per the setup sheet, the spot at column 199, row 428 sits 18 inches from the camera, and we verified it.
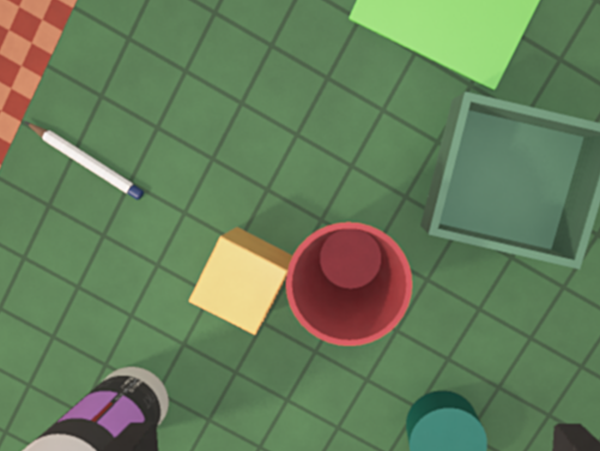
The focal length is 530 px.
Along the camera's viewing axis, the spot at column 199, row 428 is 18 inches out.
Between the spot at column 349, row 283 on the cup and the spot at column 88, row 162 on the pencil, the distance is 8.9 inches.
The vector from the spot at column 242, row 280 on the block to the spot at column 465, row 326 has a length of 7.3 inches.
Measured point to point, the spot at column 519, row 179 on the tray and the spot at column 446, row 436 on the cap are 8.2 inches apart.
